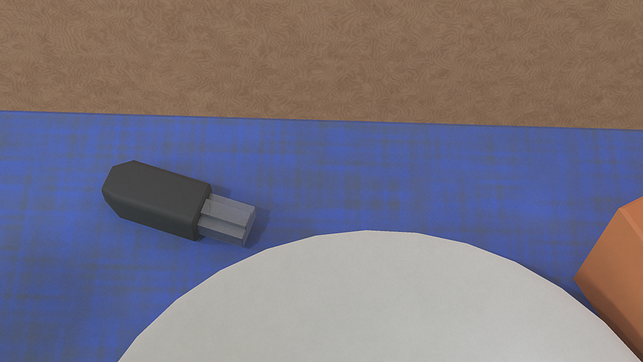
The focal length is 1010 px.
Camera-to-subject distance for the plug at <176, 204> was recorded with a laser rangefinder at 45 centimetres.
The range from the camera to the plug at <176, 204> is 45 centimetres.
